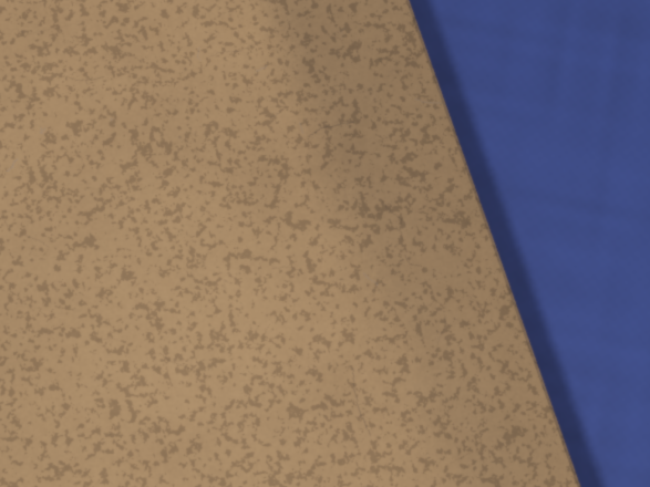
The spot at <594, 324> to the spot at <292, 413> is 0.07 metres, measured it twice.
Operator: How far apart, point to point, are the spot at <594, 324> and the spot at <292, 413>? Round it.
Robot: 0.07 metres
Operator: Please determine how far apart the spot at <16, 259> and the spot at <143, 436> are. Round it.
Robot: 0.04 metres
